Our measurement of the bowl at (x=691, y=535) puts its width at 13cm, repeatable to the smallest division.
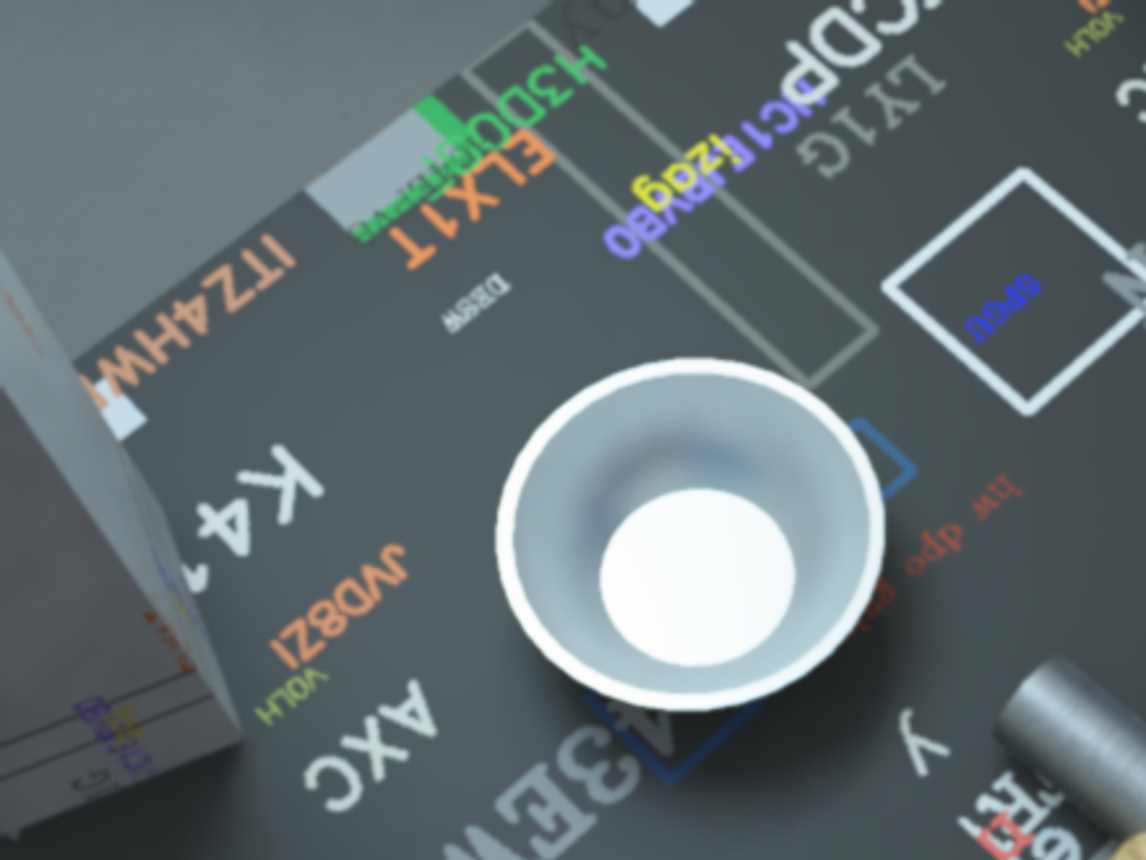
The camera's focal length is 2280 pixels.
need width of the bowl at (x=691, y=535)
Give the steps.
Actual size: about 13.0 cm (your figure)
Answer: 13.0 cm
